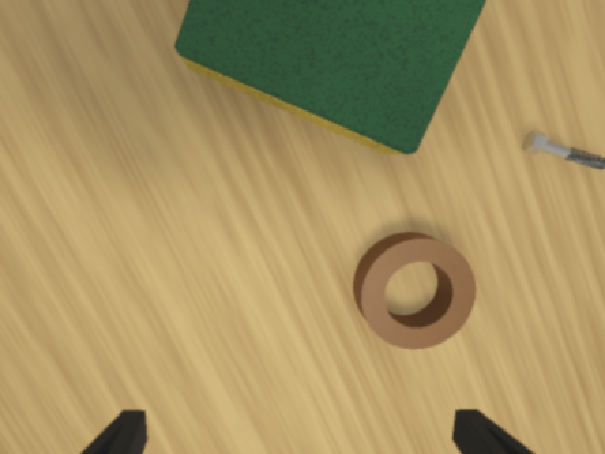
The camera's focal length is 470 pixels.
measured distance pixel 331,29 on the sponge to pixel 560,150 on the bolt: 124 mm
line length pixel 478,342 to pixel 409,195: 86 mm
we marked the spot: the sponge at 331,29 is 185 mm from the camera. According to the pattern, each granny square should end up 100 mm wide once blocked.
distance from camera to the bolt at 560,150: 232 mm
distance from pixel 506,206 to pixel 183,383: 184 mm
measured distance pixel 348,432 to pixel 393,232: 110 mm
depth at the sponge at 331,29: 185 mm
